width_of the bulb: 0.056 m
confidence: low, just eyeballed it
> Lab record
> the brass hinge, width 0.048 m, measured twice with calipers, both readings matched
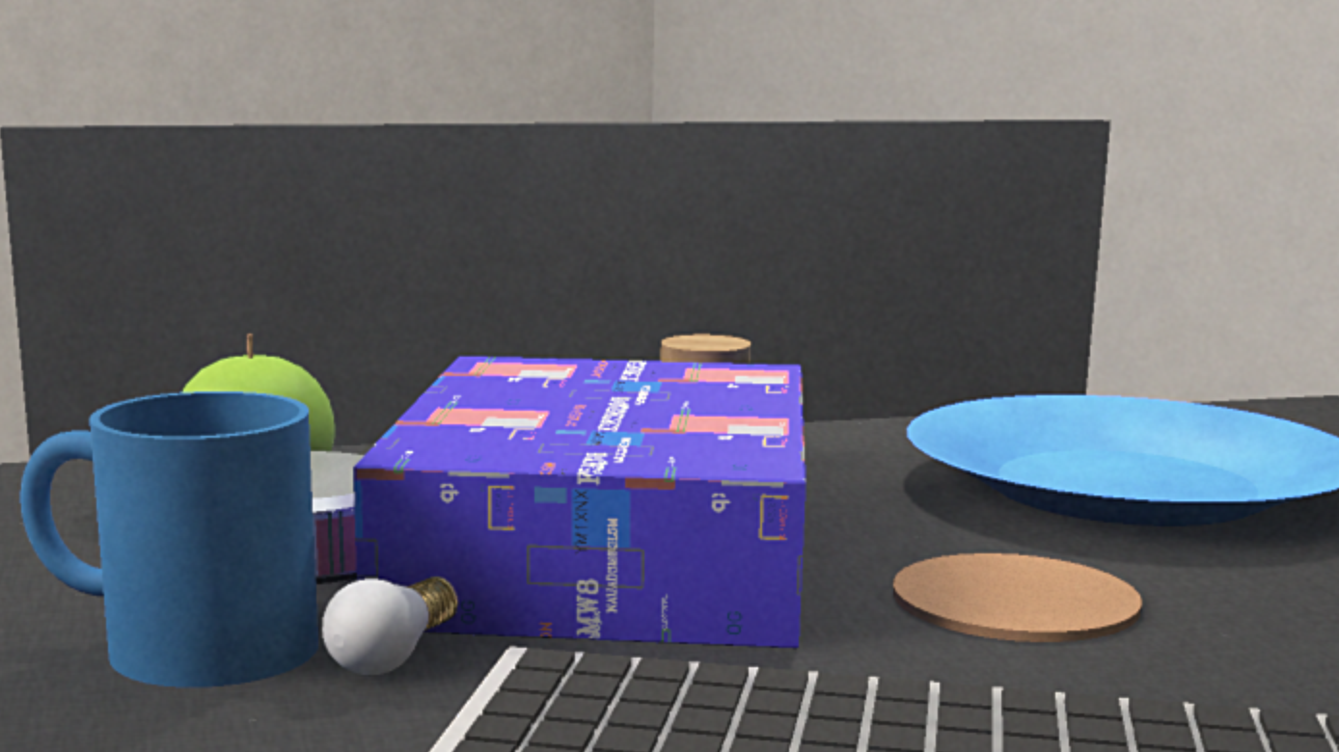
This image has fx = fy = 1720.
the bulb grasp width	0.029 m
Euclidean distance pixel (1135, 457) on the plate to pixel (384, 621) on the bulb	0.457 m
